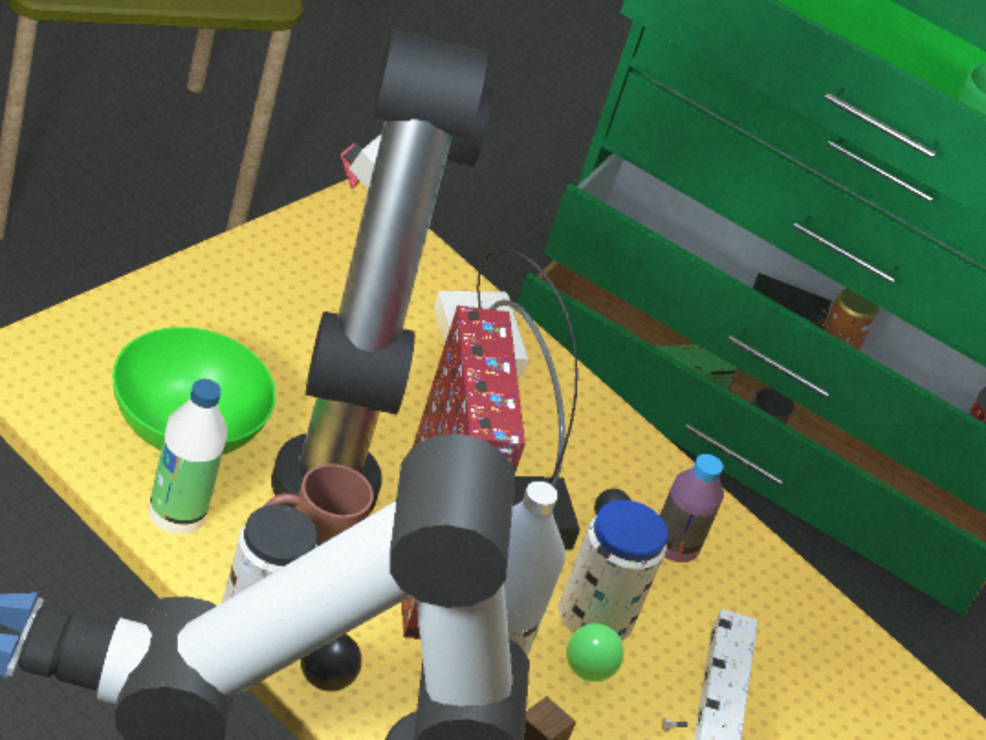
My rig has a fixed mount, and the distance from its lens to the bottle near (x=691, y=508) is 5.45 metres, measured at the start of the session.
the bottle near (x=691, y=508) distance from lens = 5.45 metres.
